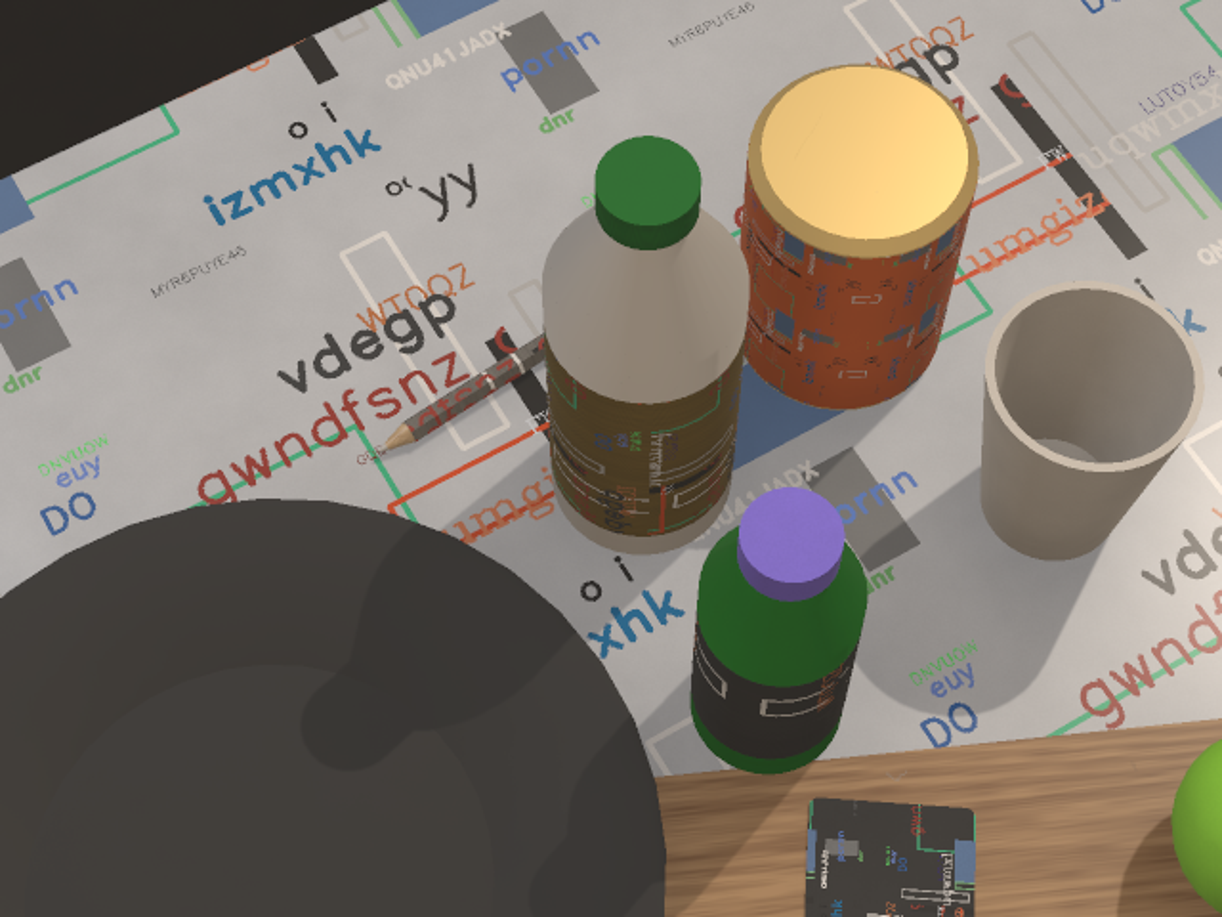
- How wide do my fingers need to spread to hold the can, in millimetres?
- Looks like 71mm.
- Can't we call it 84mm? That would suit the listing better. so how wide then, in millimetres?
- It's about 71mm across.
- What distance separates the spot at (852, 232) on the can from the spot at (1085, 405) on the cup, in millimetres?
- Around 121mm.
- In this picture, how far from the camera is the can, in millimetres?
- 753mm, roughly.
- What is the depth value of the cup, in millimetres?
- It's about 819mm away.
